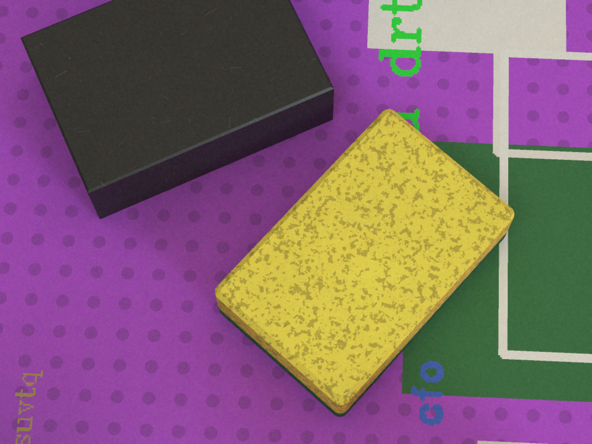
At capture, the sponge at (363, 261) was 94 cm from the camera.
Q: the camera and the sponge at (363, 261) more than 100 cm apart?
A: No.
